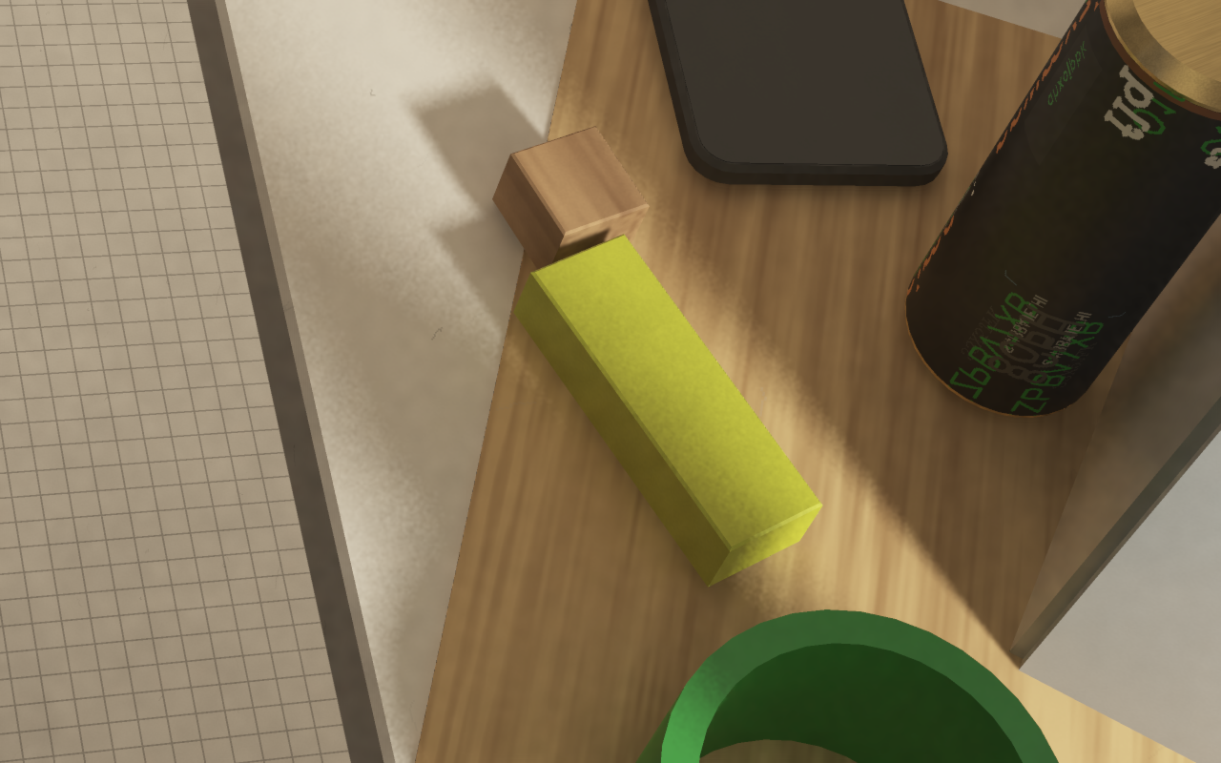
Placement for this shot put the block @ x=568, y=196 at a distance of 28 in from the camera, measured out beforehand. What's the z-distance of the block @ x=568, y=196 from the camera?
28 in
